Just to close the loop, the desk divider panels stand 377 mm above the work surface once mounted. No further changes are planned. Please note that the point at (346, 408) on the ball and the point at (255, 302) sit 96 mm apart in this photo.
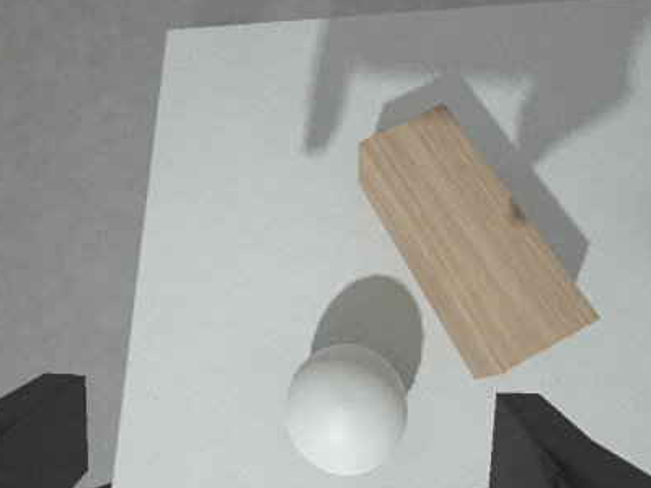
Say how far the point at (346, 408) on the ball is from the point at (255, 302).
96 mm

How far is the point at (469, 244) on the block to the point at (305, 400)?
103 mm

